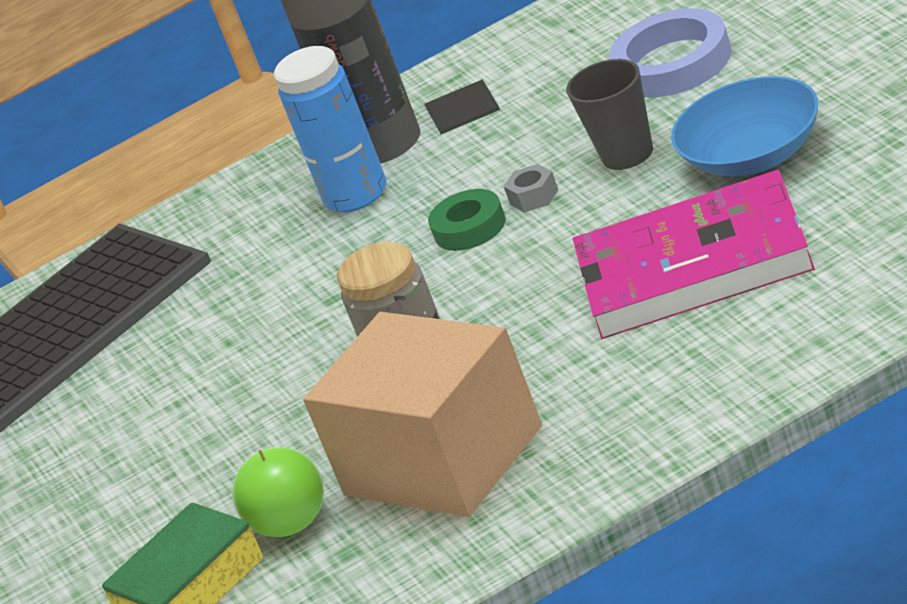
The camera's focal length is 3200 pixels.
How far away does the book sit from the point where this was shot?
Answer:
2.6 m
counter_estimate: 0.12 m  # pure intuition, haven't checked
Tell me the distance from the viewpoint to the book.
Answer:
2.6 m
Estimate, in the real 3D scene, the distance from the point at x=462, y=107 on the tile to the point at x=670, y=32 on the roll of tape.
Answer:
0.2 m
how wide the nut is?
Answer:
0.04 m
